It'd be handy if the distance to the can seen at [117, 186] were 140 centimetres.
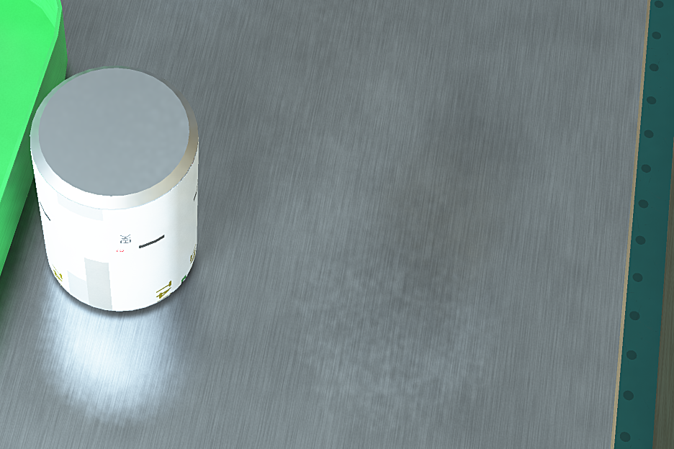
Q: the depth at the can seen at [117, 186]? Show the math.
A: Actual size: about 7.2 cm
Endpoints: (37, 188), (197, 188)
Size in pixels = 197 - 37 = 160 px
Focal length: about 1640 px
Distance from the camera = focal length * actual size / size in pixels = 1640 * 7.2 / 160 = 73.8 cm
